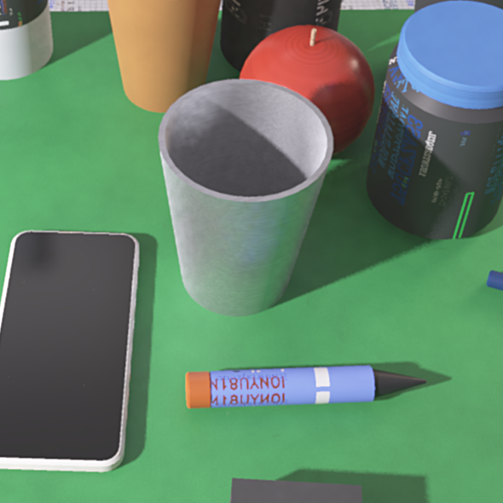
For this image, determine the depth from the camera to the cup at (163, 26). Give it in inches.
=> 25.3 inches
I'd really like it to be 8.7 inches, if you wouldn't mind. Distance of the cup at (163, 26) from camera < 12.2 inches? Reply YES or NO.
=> NO
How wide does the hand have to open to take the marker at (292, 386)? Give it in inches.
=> 0.7 inches
